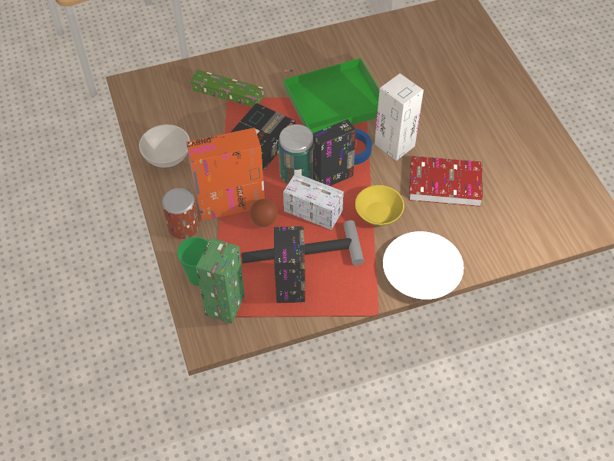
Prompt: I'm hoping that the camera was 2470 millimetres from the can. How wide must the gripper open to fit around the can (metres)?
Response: Roughly 0.07 m

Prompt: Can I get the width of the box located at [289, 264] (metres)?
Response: Roughly 0.06 m

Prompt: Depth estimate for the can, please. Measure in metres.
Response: Roughly 1.94 m

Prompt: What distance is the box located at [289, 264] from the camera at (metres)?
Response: Roughly 1.79 m

